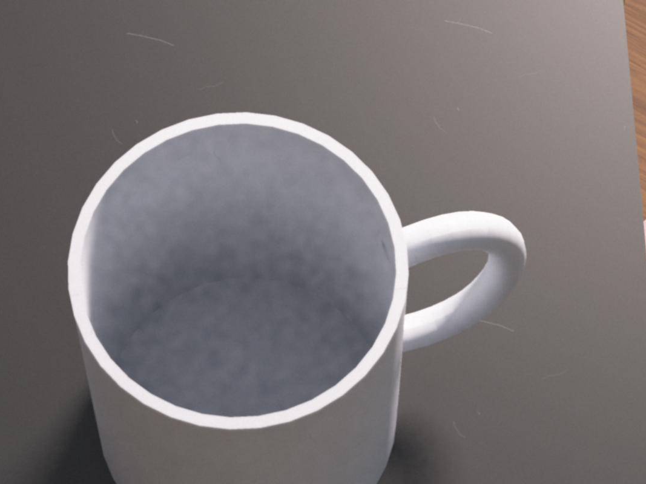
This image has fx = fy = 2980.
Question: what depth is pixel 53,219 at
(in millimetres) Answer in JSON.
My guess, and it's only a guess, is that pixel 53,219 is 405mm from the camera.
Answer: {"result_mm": 868}

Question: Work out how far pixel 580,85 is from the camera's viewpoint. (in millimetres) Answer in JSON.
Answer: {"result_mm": 884}

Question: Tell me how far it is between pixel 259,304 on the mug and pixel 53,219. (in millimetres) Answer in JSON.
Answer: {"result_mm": 67}

